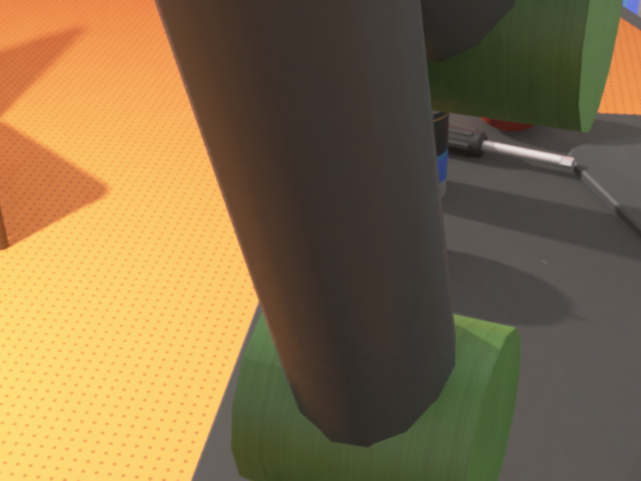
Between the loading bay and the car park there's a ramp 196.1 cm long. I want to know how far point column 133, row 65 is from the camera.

The camera is 308.5 cm from point column 133, row 65.

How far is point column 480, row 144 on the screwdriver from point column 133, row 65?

Somewhere around 235.5 cm.

